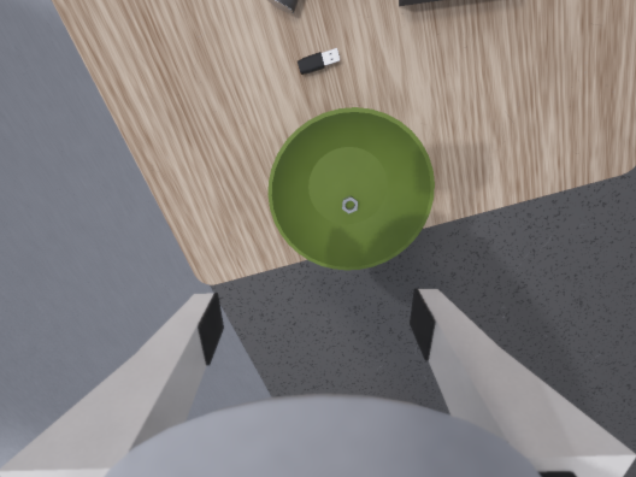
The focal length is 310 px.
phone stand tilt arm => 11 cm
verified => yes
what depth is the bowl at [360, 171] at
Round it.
Approx. 26 cm.
